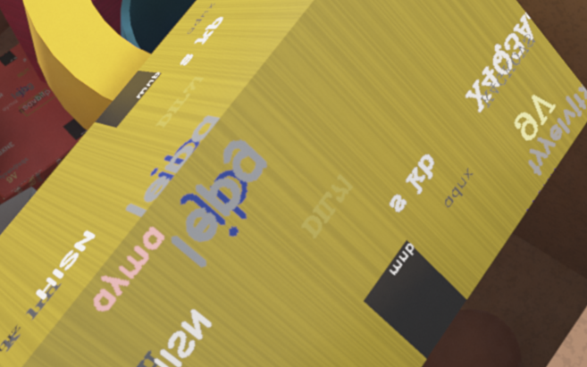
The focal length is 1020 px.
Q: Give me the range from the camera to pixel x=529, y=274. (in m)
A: 0.49 meters
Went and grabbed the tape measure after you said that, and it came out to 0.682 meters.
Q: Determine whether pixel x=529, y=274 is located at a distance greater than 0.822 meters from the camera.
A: no
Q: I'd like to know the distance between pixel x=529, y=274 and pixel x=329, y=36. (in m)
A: 0.388 meters
